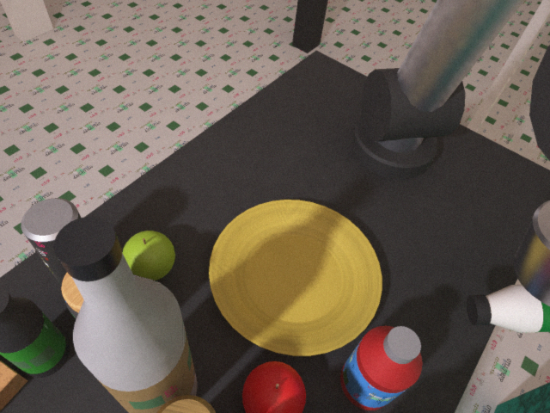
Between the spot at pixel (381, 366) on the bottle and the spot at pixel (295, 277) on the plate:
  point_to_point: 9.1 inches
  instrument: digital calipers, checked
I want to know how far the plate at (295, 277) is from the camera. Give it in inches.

27.1 inches

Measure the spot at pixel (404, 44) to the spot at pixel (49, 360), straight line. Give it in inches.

121.4 inches

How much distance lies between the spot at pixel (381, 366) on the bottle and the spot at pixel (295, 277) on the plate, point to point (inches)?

9.1 inches

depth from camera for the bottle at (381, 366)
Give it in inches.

19.2 inches

